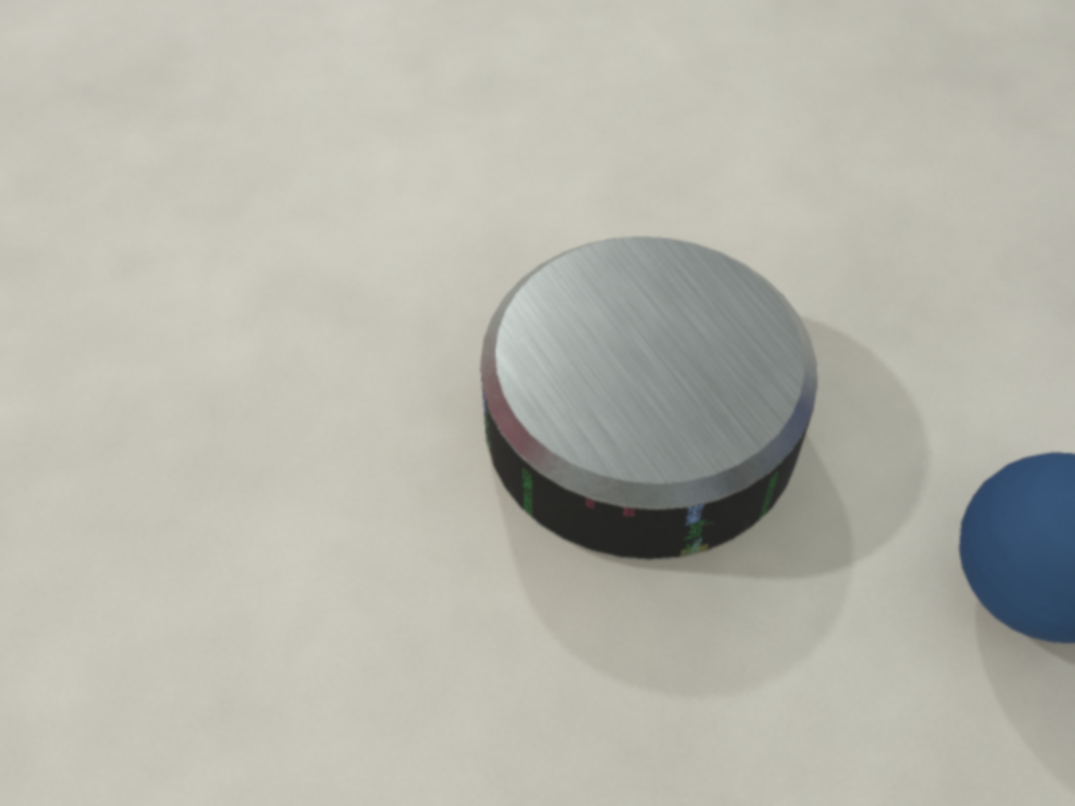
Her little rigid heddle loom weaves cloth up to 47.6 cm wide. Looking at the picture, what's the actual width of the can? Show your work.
Depth ~ 29.8 cm
Edge pixels: (484, 410), (817, 385)
Apparent size = sqrt((817 - 484)**2 + (410 - 385)**2) = 334 px
Focal length ~ 1210 px
Actual size = depth * apparent size / focal length = 29.8 * 334 / 1210 = 8.2 cm
